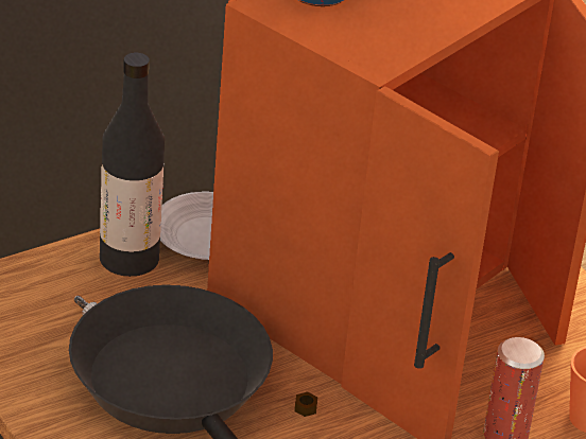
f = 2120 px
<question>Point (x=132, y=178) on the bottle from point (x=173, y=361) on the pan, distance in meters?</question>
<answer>Straight line: 0.23m.</answer>
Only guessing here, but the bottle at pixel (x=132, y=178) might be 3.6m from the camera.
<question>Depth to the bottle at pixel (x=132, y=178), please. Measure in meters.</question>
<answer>Roughly 2.57m.</answer>
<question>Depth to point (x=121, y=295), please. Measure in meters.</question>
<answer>The depth is 2.56m.</answer>
